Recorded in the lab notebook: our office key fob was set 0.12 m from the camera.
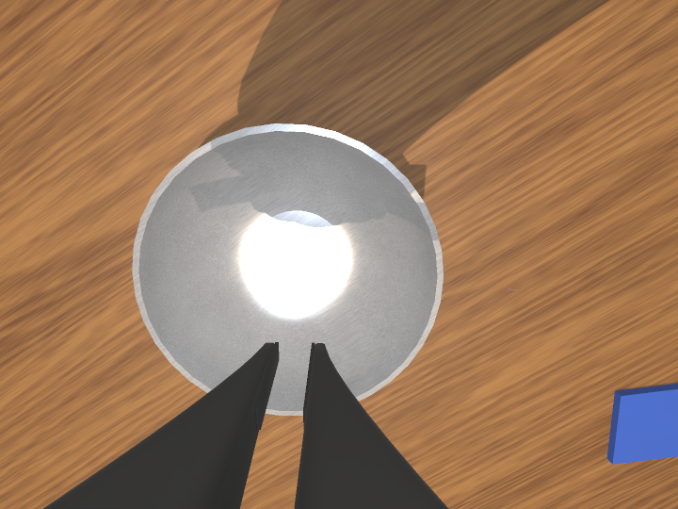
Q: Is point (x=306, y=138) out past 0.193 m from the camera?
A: No.
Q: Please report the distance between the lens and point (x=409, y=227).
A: I'd say 0.189 m.
